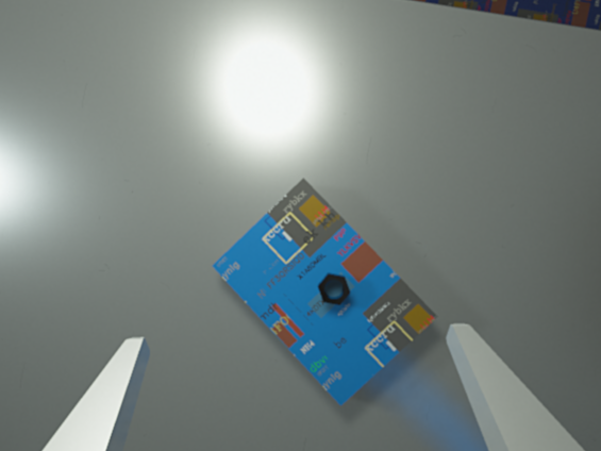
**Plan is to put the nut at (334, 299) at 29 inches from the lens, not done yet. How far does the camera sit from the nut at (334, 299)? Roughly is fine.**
It's about 14 inches away.

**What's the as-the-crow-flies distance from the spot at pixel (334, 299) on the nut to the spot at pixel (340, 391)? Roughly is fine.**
That's roughly 3 inches.

